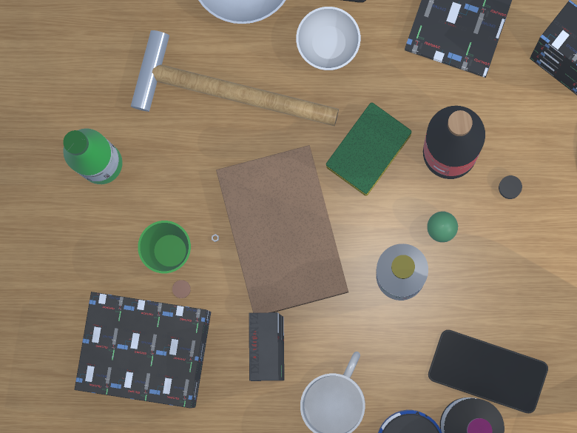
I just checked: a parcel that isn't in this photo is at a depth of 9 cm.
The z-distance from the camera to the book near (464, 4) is 262 cm.
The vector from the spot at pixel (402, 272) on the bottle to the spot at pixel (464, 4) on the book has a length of 44 cm.
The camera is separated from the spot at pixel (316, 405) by 259 cm.
